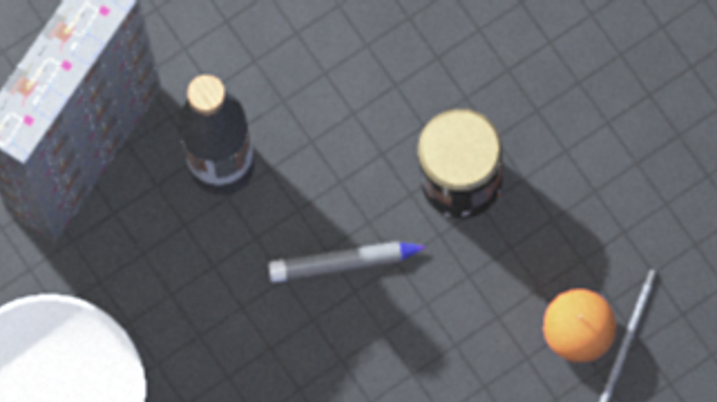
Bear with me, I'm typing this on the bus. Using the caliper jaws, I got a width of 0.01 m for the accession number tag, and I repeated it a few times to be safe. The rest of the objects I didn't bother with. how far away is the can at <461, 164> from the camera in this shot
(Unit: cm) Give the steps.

Actual size ≈ 7.1 cm
Endpoints: (421, 164), (501, 164)
Size in the image = 501 − 421 = 80 px
Focal length ≈ 4590 px
Distance from the camera = focal length × actual size / size in the image = 4590 × 7.1 / 80 = 407.4 cm
